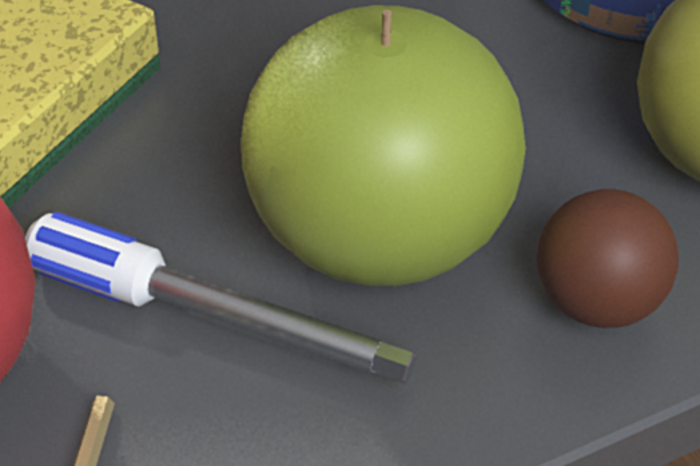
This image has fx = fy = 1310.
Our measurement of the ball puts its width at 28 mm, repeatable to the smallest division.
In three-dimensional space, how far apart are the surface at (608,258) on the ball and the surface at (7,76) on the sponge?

Straight line: 145 mm.

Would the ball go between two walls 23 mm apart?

No.

